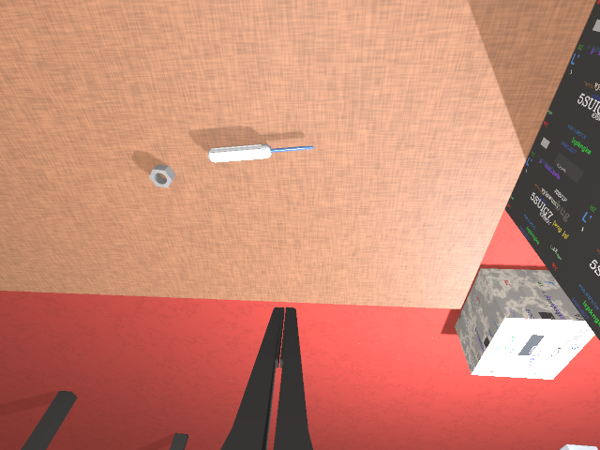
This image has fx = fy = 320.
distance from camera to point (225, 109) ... 359 mm
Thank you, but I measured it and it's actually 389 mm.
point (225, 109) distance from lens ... 389 mm
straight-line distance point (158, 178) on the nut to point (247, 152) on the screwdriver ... 146 mm
